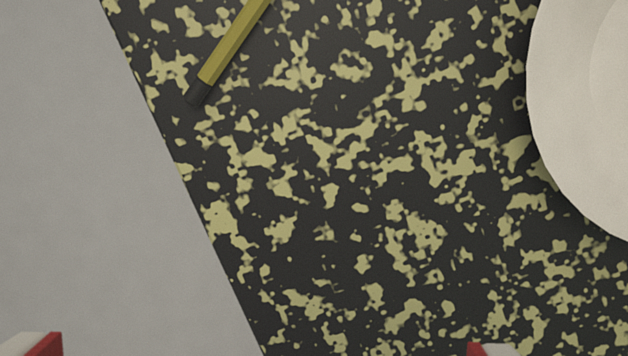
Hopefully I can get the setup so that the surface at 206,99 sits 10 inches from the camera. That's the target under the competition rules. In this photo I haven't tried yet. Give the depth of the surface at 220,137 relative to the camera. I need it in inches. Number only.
8.4
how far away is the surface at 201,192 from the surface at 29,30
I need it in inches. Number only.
40.9
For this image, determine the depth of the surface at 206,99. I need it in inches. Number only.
8.2
